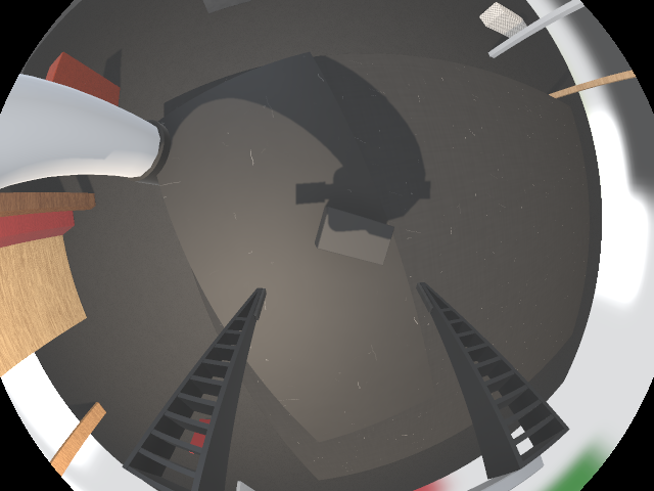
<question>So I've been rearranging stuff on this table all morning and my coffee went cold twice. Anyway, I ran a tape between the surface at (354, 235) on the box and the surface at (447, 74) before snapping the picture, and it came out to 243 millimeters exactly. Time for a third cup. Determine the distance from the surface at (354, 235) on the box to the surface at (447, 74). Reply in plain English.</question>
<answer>That's given as 243 millimeters.</answer>
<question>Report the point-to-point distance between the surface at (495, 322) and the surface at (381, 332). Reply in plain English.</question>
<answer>196 millimeters</answer>
